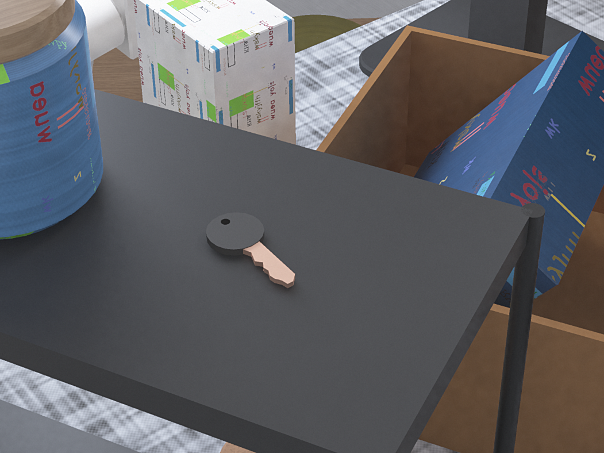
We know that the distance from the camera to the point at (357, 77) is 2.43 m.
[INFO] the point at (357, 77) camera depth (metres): 2.43
